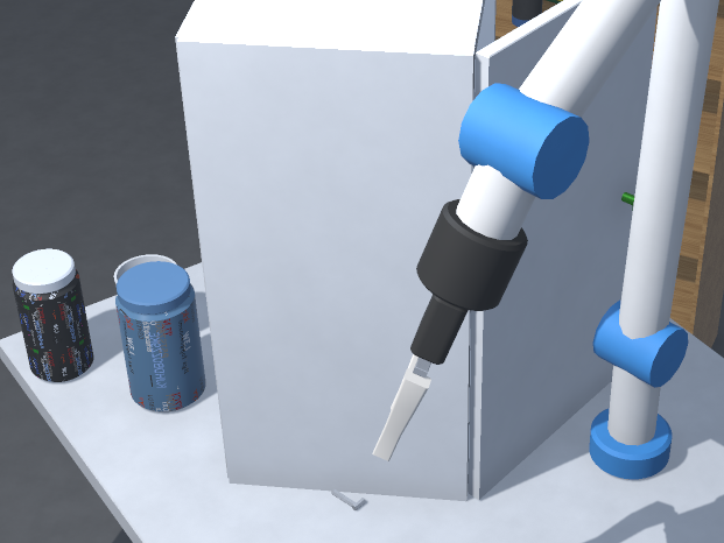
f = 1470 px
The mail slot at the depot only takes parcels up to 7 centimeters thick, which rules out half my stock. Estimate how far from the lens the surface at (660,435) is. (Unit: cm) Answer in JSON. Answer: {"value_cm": 151}
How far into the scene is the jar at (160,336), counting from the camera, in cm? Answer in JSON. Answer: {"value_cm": 155}
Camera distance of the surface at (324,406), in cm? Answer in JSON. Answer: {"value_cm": 144}
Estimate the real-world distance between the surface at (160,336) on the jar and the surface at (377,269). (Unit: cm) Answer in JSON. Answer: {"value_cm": 32}
